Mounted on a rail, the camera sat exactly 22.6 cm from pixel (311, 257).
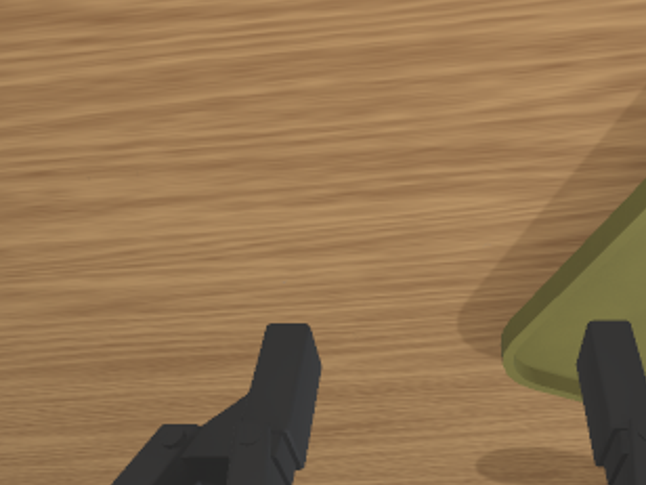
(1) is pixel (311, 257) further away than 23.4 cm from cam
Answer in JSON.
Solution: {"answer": false}
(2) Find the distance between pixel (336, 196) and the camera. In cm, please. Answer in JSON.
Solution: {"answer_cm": 20.2}
